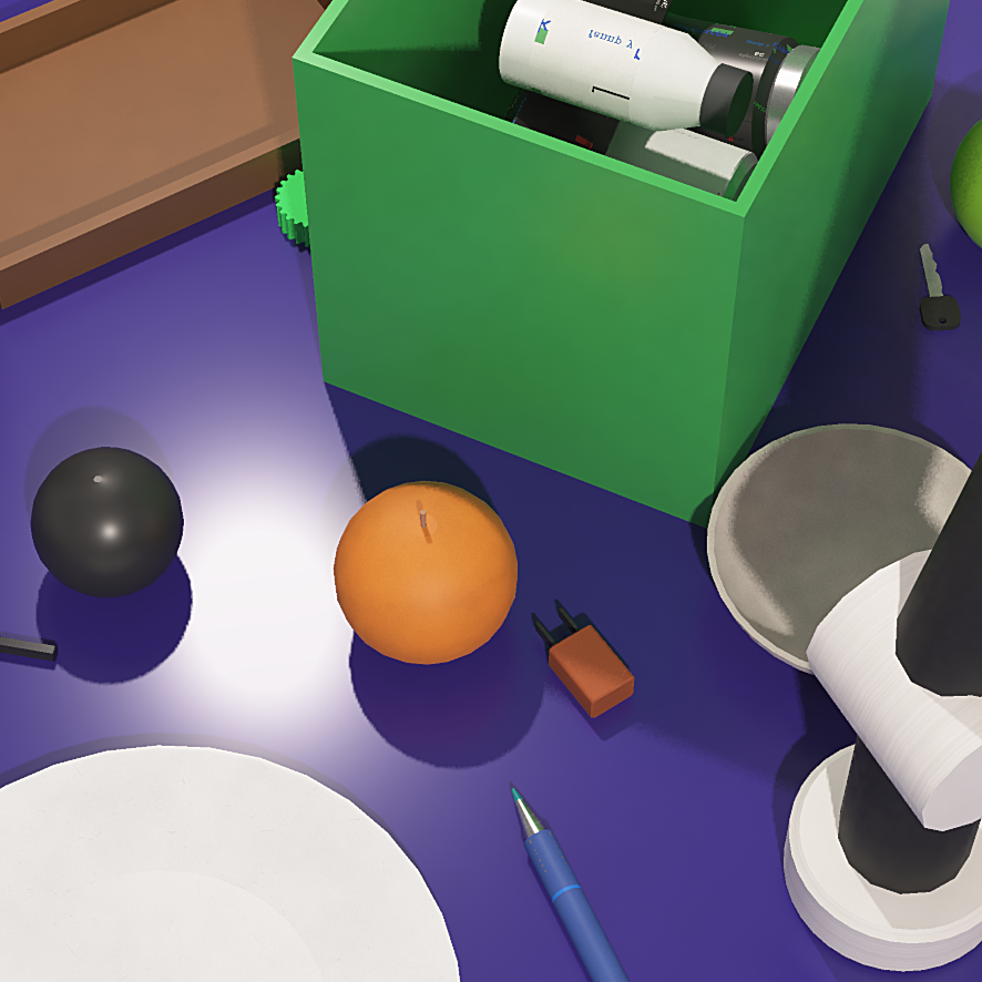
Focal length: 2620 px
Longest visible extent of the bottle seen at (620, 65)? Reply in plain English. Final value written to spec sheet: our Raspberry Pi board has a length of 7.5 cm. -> I'd put the bottle seen at (620, 65) at 11.4 cm.
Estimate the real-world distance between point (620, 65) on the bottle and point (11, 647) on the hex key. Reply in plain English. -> It's about 37.2 cm.
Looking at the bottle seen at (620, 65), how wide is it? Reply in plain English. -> 4.5 cm, roughly.
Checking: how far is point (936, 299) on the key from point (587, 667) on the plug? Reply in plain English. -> I'd say 27.8 cm.
